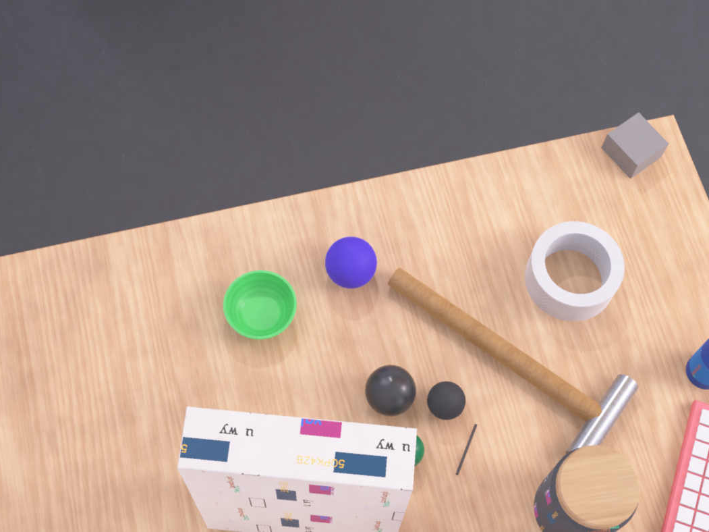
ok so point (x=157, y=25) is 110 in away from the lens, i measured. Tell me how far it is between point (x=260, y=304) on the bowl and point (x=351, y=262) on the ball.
about 5.3 in
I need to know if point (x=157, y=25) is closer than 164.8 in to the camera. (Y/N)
Y
